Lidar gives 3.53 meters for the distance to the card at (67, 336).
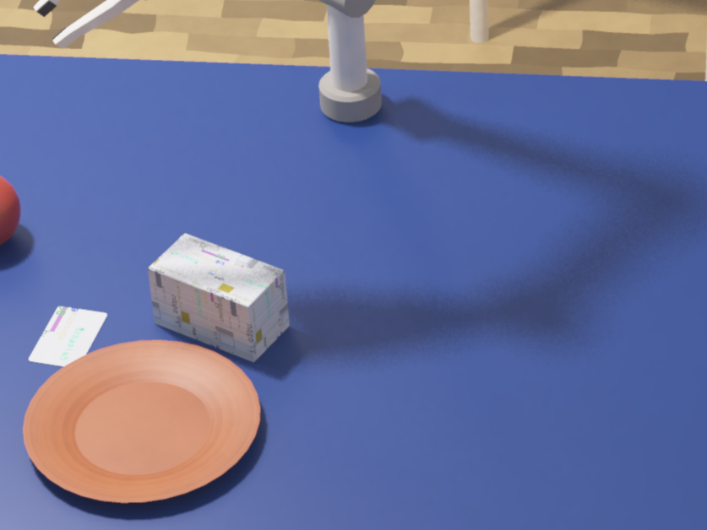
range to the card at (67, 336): 3.53 meters
